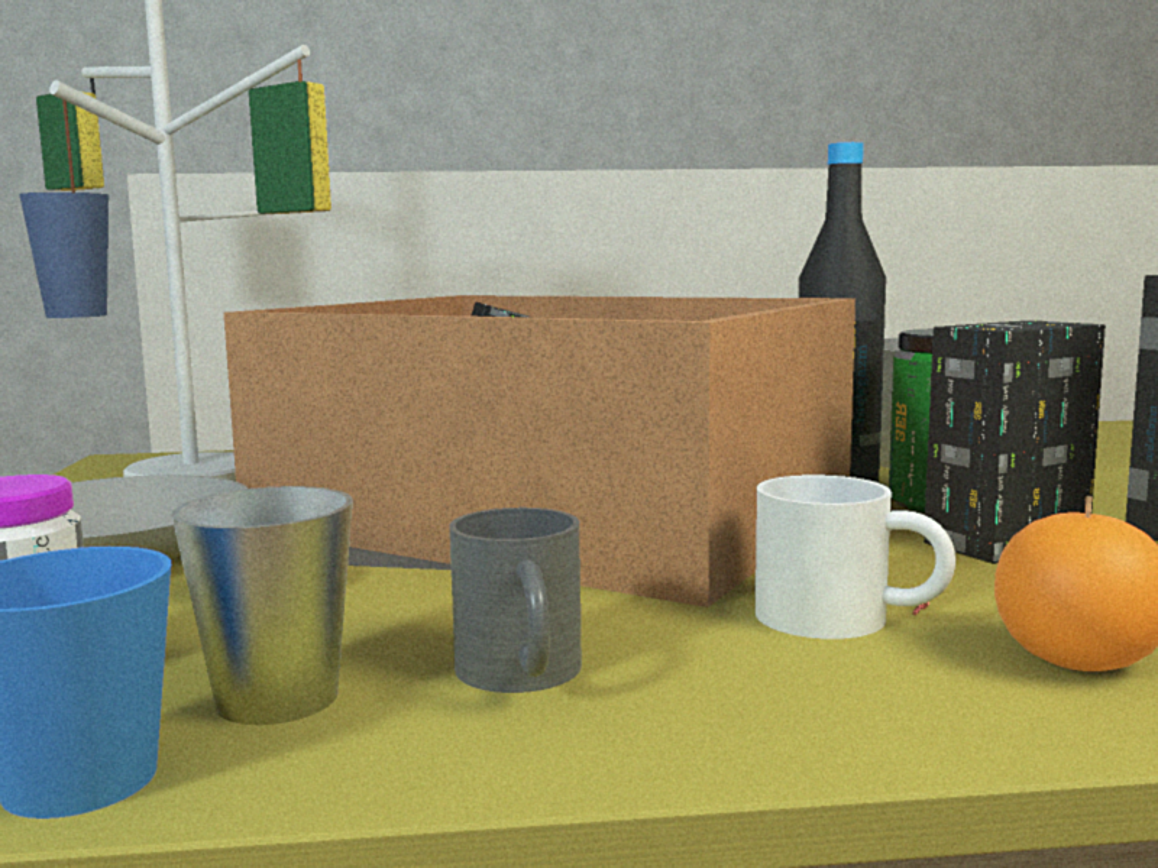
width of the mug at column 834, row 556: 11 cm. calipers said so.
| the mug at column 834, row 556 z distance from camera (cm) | 58.2 |
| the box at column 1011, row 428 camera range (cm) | 71.1 |
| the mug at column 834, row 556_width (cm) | 11 |
